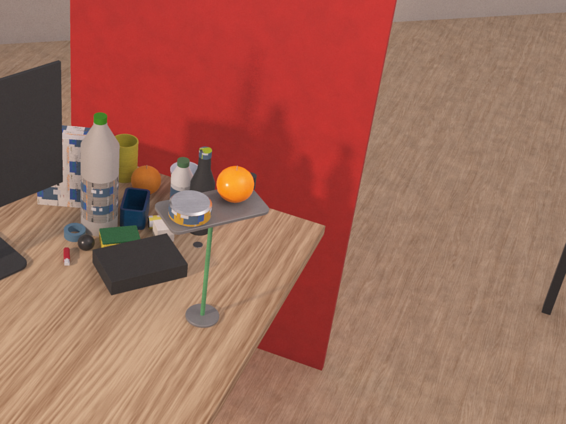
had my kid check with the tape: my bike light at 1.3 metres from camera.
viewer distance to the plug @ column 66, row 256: 2.3 metres
